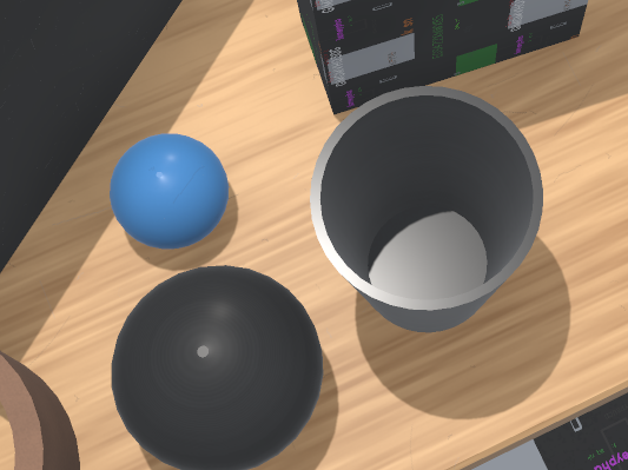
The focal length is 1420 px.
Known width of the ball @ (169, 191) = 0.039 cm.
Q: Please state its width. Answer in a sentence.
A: 0.039 cm can't be right. It looks like about 0.039 meters.
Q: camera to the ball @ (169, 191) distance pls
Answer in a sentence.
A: It's 0.469 meters away.
